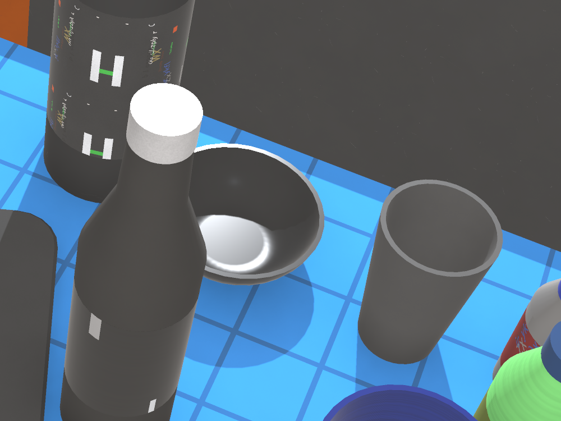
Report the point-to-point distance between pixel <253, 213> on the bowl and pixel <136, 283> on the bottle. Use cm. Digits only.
23.6
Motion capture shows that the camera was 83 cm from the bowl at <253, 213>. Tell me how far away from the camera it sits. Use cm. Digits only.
83
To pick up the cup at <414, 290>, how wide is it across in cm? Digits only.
6
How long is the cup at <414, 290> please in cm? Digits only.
10.7
